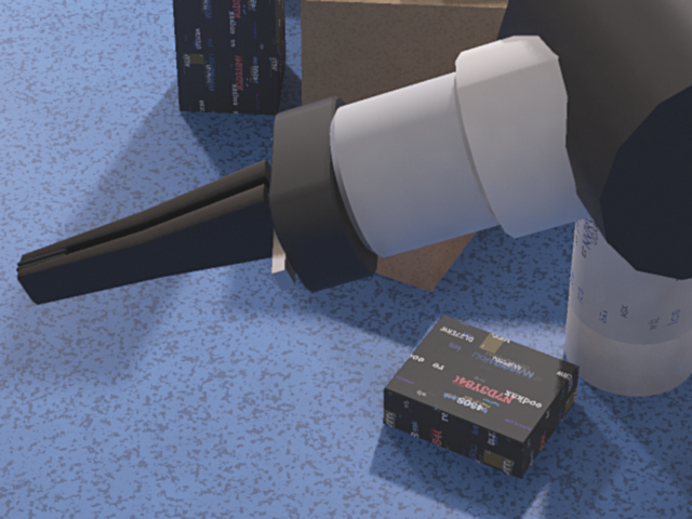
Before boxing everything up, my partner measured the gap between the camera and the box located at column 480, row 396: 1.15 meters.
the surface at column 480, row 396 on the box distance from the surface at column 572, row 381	0.06 meters
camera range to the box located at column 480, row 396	1.15 meters
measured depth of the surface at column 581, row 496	1.13 meters
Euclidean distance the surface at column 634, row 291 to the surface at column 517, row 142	0.39 meters
